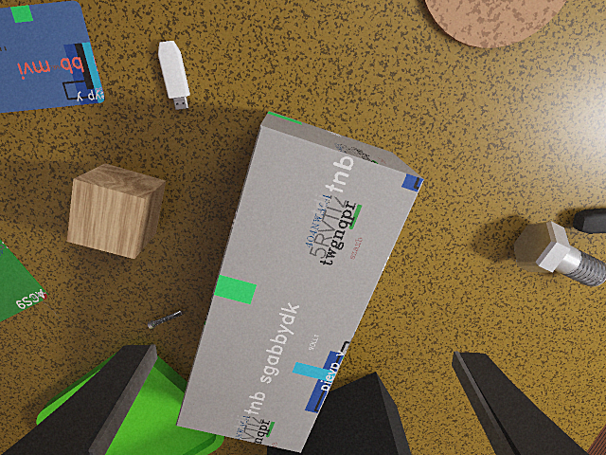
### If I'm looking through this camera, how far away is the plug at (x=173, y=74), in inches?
Approx. 9 inches.

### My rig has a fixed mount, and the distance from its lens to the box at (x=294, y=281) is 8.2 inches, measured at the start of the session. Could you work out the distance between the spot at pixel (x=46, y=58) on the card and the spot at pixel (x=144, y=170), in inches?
Approx. 3.2 inches.

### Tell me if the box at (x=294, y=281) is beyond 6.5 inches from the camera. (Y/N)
Y.

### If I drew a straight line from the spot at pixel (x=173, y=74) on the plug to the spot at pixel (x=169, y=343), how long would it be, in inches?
Approx. 7.7 inches.

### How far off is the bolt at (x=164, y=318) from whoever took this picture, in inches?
Approx. 11.4 inches.

